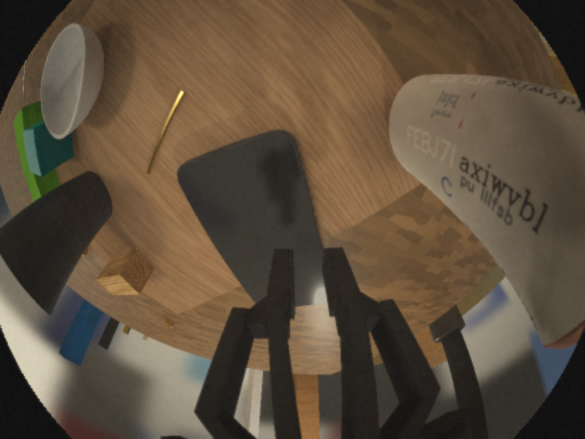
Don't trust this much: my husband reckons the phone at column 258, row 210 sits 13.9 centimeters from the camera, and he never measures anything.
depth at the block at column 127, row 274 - 13.2 centimeters
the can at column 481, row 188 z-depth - 3.5 centimeters
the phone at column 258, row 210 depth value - 11.7 centimeters
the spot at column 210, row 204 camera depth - 11.4 centimeters
